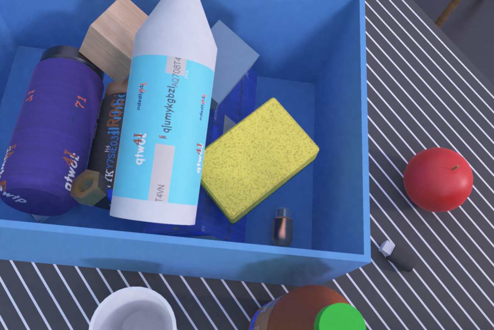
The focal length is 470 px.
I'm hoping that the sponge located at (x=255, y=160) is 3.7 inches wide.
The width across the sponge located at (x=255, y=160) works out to 2.7 inches.
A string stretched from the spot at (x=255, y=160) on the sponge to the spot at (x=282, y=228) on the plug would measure 4.8 inches.
